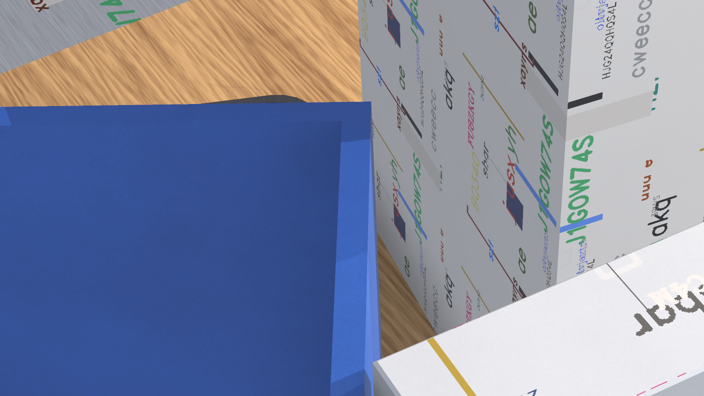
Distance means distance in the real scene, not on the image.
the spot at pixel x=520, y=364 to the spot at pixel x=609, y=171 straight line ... 10 centimetres
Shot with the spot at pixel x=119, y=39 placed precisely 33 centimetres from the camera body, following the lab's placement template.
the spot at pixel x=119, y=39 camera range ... 33 centimetres
